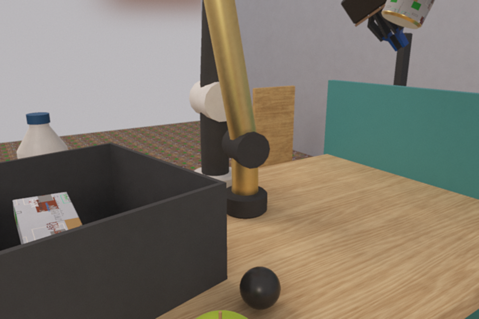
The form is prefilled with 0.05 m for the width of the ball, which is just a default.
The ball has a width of 0.04 m.
